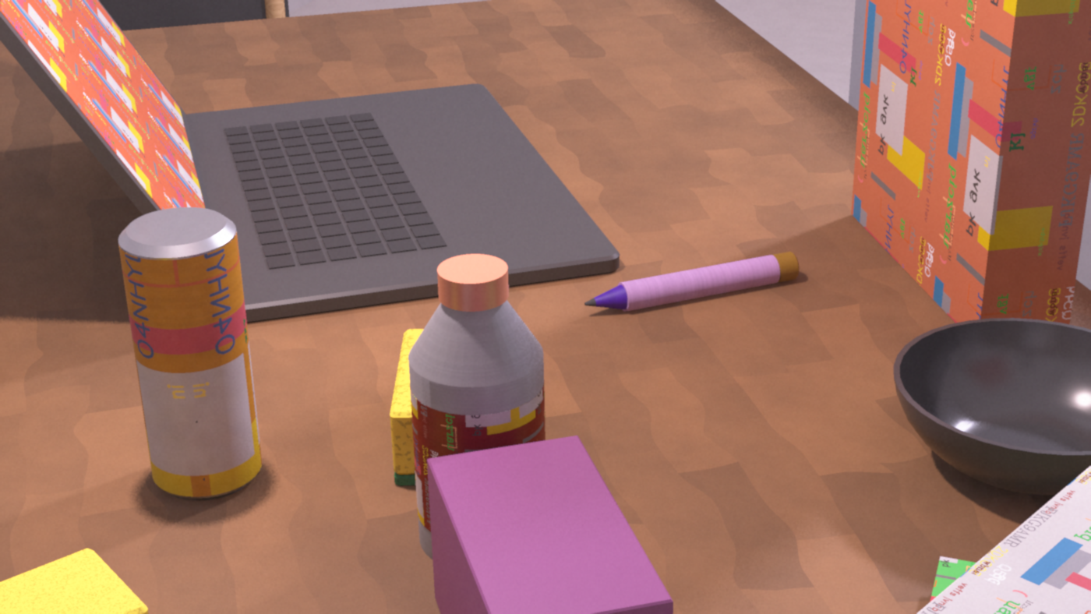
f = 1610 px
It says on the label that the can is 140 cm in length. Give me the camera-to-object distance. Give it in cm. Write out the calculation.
140 cm can't be right, so I'll go by the picture.
True size ≈ 14.0 cm
Endpoints: (173, 208), (214, 498)
Size in the image = √((214 − 173)² + (498 − 208)²) = 293 px
Distance = focal length × true size / size in the image = 1610 × 14.0 / 293 = 76.9 cm
